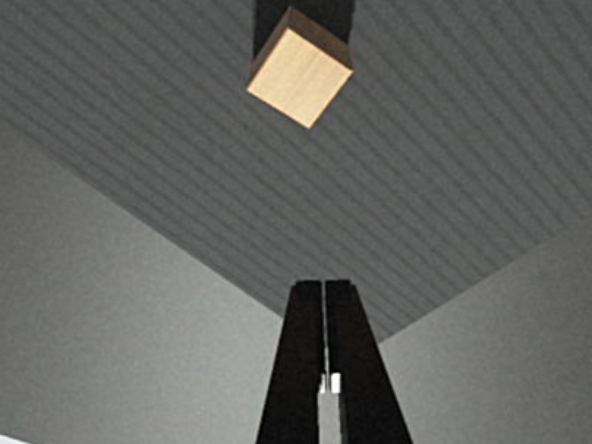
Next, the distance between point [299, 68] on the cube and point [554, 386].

31.3 centimetres

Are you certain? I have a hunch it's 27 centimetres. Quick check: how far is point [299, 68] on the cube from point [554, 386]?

31.3 centimetres

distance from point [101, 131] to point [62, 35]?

5 centimetres

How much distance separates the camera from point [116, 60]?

24.3 centimetres

